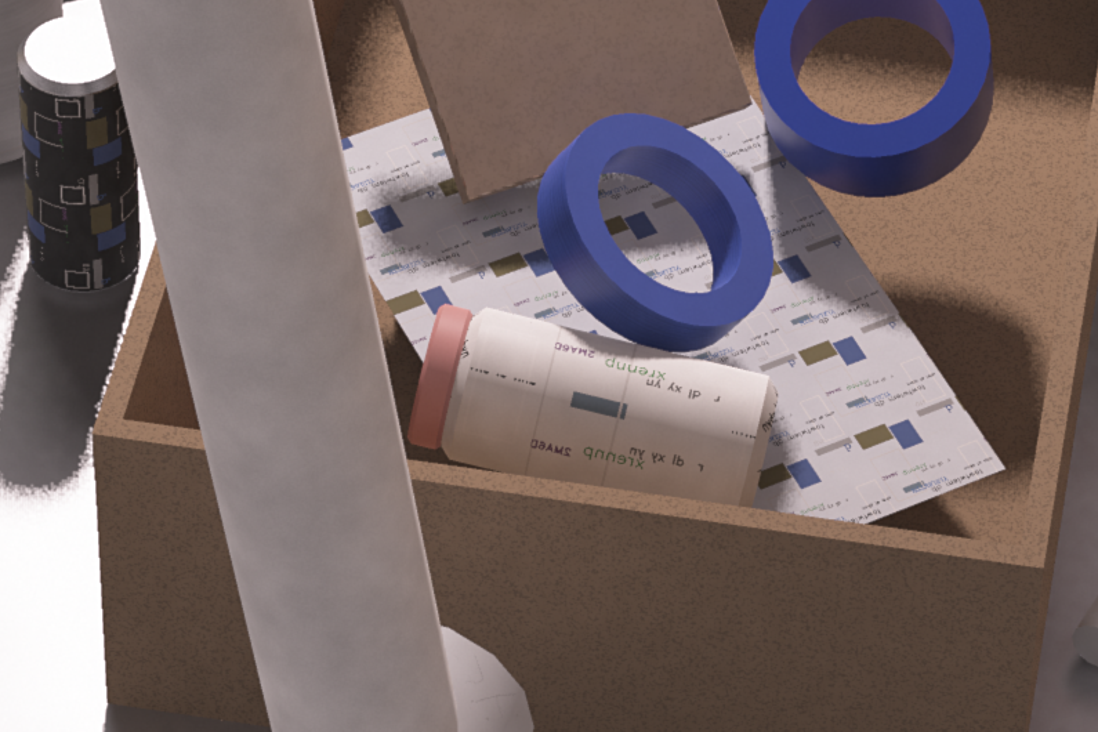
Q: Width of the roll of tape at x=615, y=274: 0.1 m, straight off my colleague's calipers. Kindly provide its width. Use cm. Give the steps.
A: Real span ~ 10.0 cm (as stated)
No estimate is needed, so the answer is 10.0 cm.
